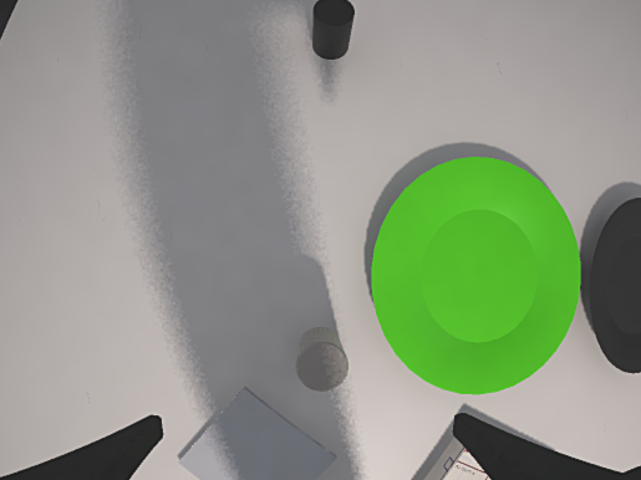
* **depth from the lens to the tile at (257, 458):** 11 in.
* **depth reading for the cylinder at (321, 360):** 9 in.
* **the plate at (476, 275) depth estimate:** 12 in.
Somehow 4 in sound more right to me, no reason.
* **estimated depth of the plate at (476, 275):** 12 in.
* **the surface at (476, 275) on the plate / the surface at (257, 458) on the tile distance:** 9 in.
